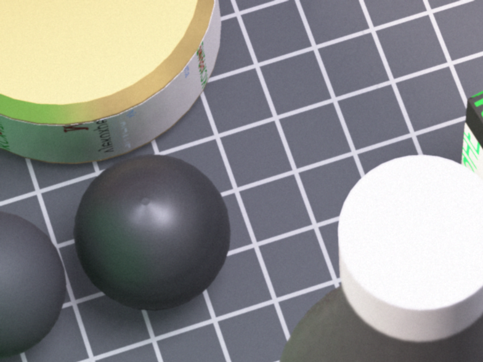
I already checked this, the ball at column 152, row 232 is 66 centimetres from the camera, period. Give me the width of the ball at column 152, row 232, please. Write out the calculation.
Depth: about 66.0 cm, as given
Endpoints: (74, 244), (228, 220)
Apparent size = sqrt((228 - 74)^2 + (244 - 220)^2) = 156 px
Focal length: about 2420 px
Real size = depth * apparent size / focal length = 66.0 * 156 / 2420 = 4.3 cm
